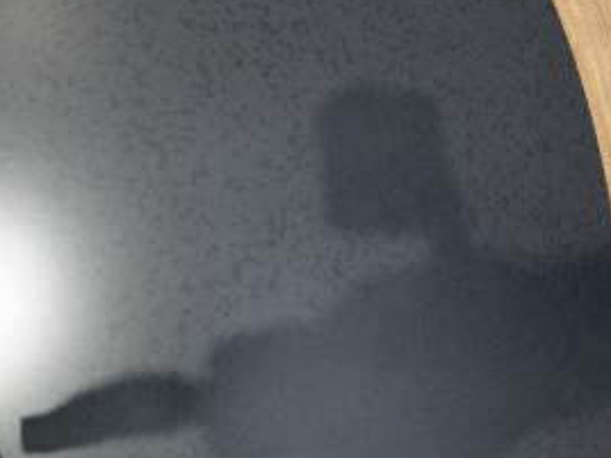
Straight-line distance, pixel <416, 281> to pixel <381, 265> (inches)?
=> About 0.5 inches.
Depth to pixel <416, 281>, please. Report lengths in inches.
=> About 6.5 inches.
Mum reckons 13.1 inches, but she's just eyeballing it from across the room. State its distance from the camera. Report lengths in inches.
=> About 6.5 inches.
